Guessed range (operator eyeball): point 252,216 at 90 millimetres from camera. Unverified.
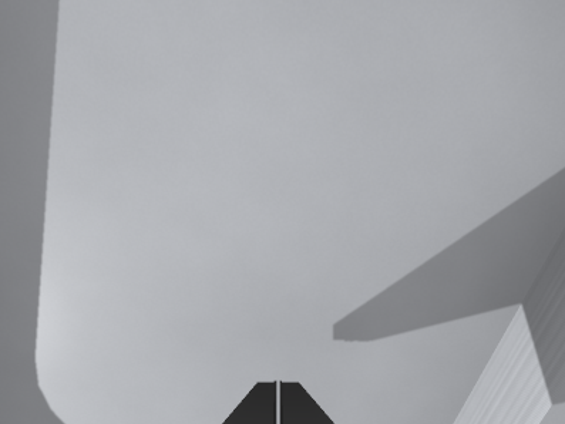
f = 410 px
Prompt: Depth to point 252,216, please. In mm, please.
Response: 119 mm.

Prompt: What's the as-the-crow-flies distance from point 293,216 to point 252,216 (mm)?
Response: 12 mm.

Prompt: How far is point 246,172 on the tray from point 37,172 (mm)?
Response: 59 mm.

